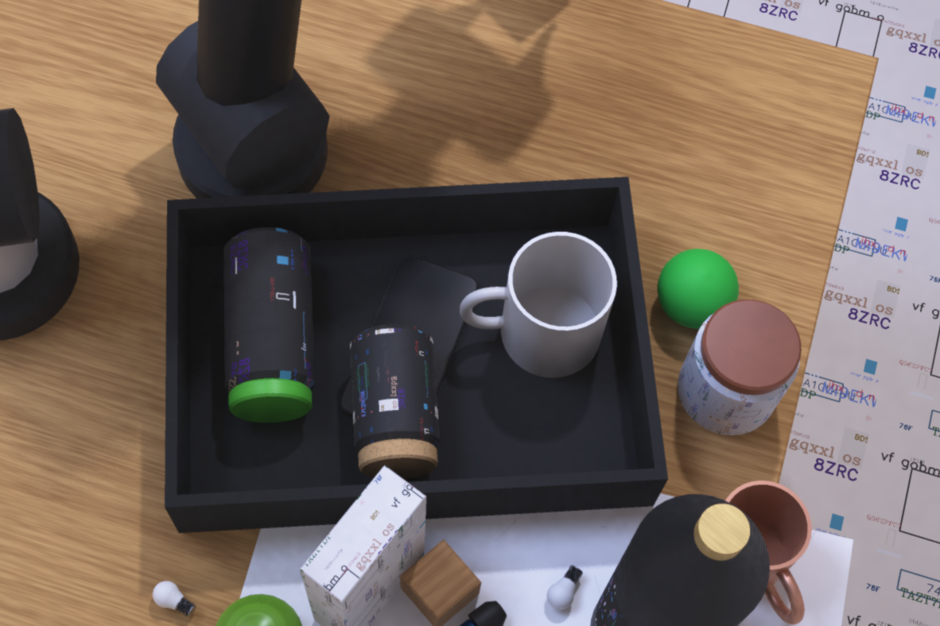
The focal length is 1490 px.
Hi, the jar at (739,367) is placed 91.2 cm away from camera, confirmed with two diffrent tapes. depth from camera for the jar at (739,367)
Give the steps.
Depth ≈ 91.2 cm (as stated)
No estimate is needed, so the answer is 91.2 cm.
